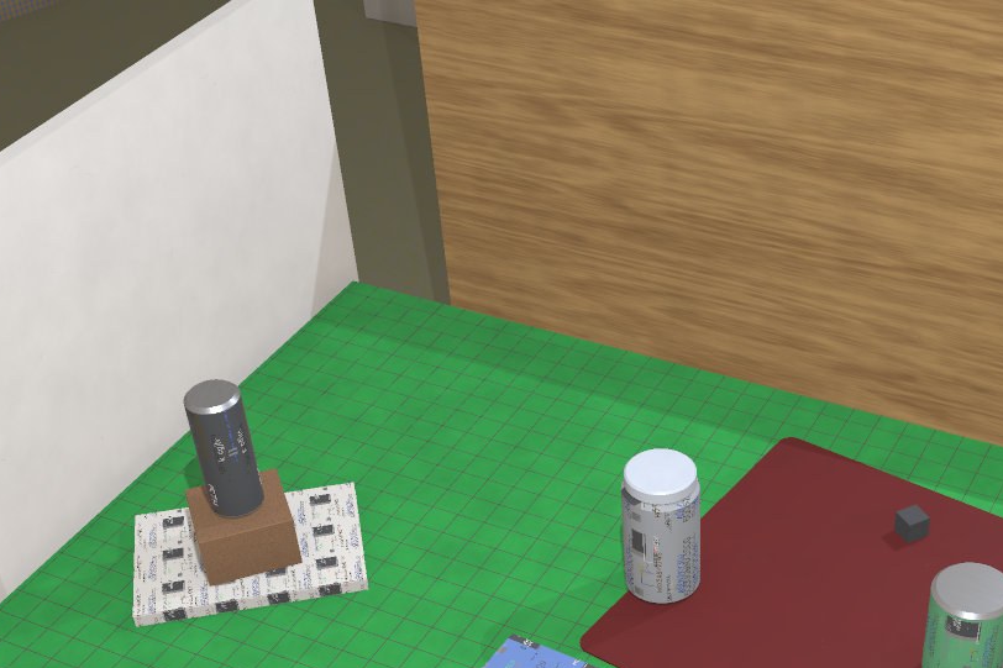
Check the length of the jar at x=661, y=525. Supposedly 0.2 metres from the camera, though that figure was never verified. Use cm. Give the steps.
Distance ≈ 158.5 cm
Edges: (660, 448), (660, 603)
Apparent span = 603 - 448 = 155 px
Focal length ≈ 1660 px
True span = distance × apparent span / focal length = 158.5 × 155 / 1660 = 14.8 cm
